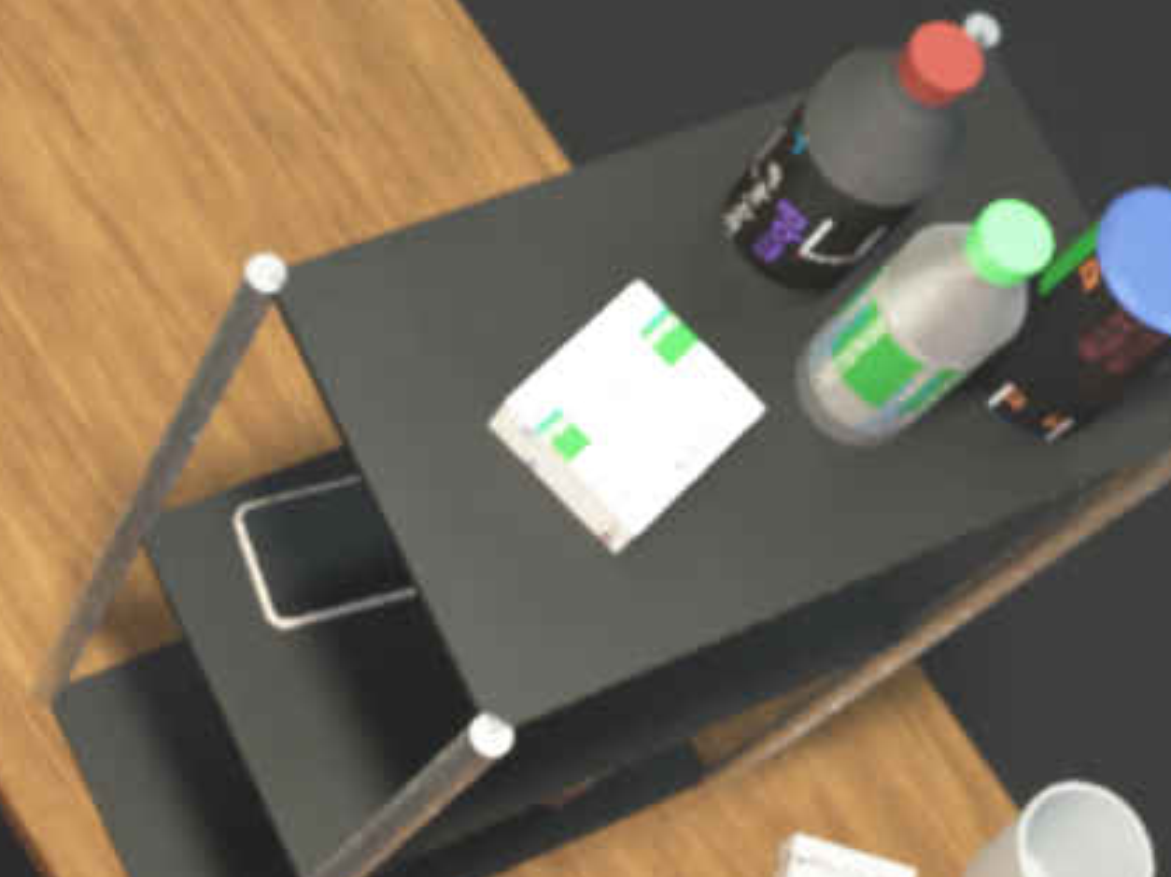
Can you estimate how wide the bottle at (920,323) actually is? roughly 54 mm
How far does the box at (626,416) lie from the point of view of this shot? roughly 1147 mm
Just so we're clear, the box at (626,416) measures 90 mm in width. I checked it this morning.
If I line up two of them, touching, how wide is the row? 180 mm
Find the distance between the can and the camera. roughly 1132 mm
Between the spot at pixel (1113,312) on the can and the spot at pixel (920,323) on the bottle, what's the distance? roughly 85 mm
